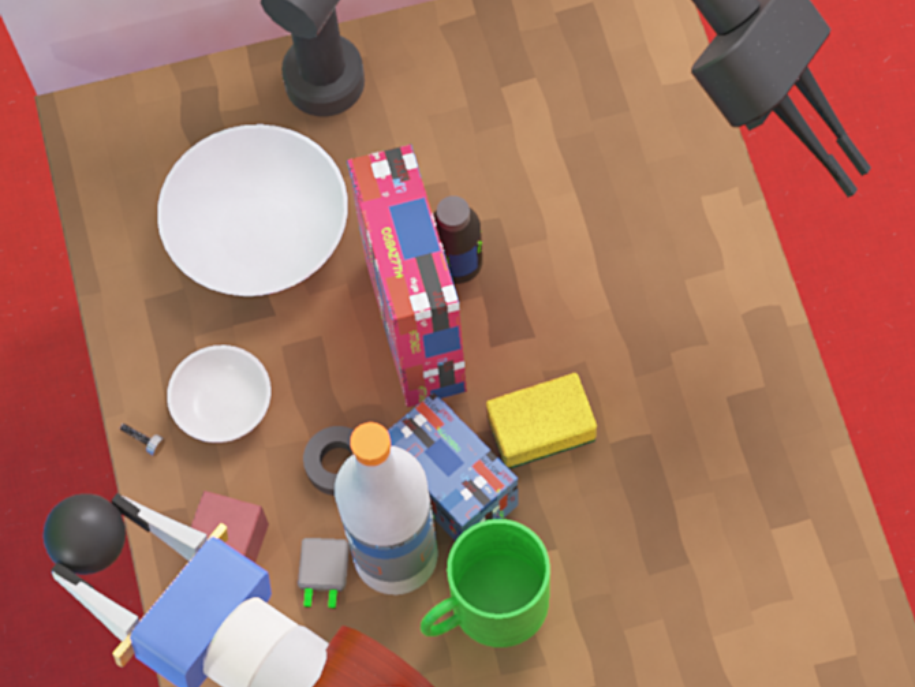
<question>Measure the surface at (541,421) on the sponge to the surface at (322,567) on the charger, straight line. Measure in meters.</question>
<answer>0.24 m</answer>
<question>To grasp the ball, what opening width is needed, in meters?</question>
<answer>0.06 m</answer>
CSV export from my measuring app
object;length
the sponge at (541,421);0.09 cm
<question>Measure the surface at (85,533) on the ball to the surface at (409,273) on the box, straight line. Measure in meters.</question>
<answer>0.37 m</answer>
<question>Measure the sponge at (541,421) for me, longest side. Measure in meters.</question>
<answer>0.09 cm can't be right. It looks like about 0.09 m.</answer>
